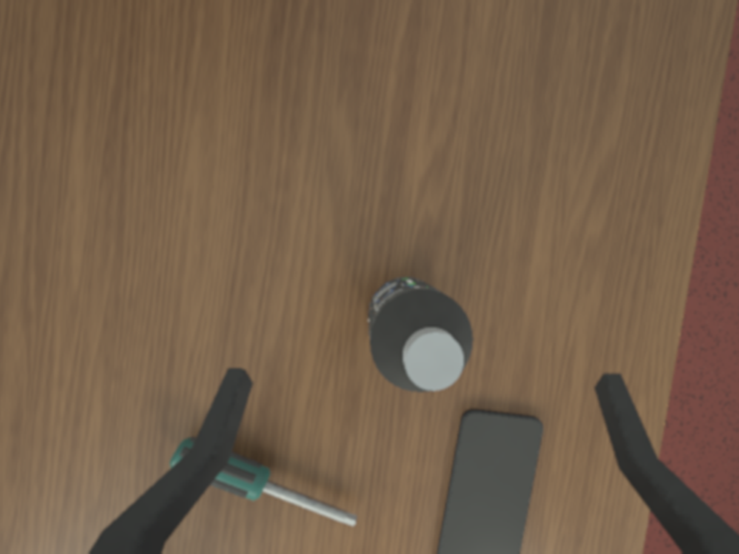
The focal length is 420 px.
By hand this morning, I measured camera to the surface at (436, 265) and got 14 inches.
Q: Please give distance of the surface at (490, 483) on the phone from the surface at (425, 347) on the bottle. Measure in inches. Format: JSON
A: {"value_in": 9.1}
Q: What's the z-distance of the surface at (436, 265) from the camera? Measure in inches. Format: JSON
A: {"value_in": 14}
